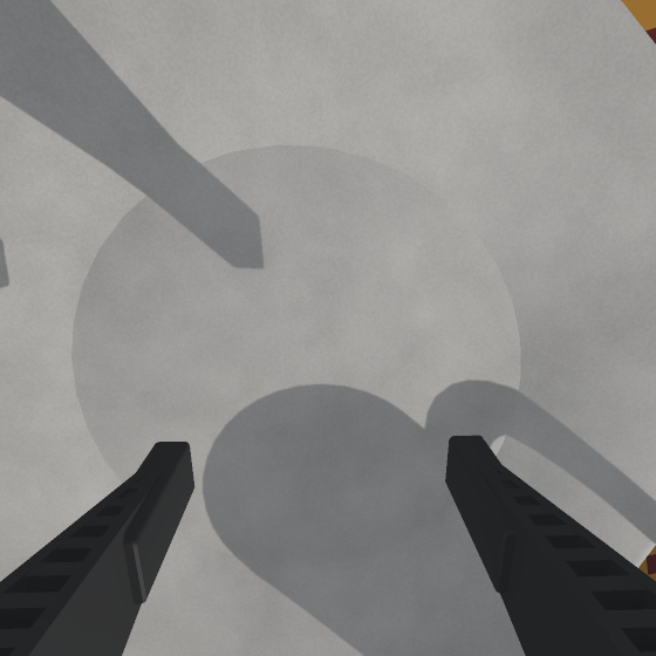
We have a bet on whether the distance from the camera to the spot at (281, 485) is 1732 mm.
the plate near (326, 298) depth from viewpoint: 132 mm
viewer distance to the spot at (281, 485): 151 mm
